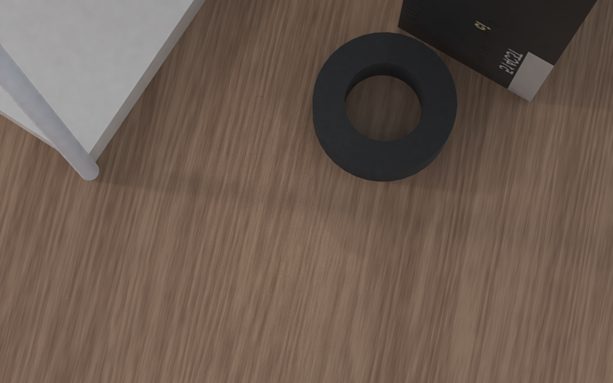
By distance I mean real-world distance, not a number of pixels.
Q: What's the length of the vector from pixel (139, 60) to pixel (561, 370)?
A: 0.209m.
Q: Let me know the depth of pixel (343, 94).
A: 0.537m.
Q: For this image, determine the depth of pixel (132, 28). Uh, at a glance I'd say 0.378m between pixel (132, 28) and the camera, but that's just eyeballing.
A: 0.545m.
